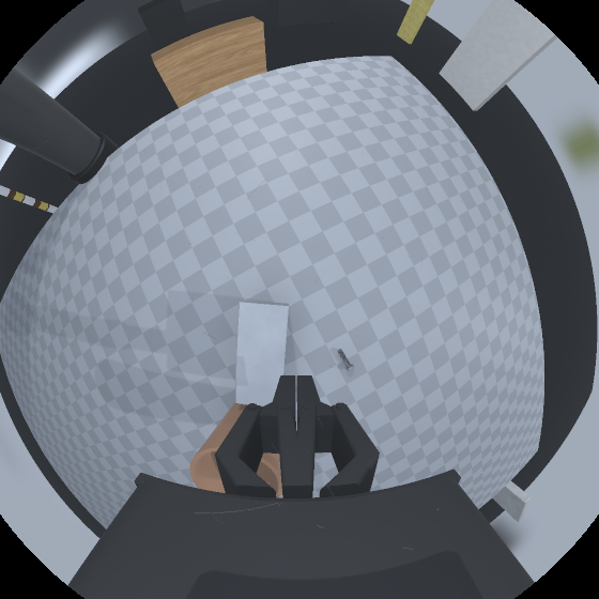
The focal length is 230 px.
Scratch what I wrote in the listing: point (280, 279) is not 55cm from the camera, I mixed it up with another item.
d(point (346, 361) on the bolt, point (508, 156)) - 269cm
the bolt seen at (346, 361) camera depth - 22.9cm
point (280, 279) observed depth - 23cm
